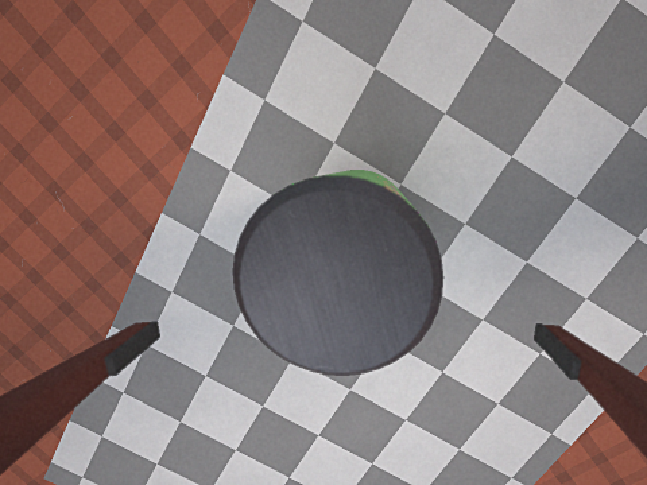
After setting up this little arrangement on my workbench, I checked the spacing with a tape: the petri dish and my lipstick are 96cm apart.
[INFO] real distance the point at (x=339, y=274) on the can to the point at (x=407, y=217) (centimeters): 2.6
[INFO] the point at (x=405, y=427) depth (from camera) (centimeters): 24.6
